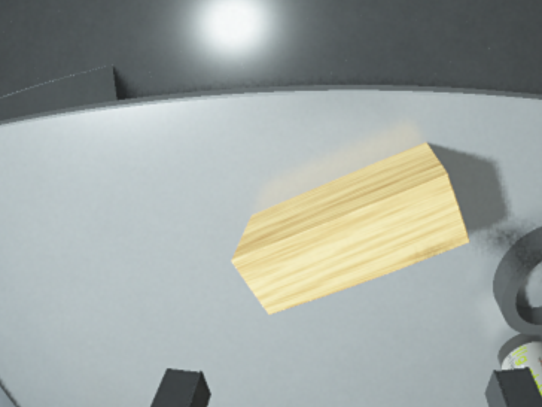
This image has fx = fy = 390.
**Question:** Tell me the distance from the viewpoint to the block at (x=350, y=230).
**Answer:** 8.1 inches

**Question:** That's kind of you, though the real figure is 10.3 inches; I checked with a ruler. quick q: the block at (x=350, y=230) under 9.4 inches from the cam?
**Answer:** No

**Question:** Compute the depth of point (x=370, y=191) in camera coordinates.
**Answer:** 10.7 inches

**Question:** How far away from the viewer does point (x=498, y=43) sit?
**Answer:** 36 inches

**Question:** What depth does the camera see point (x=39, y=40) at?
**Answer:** 45.4 inches

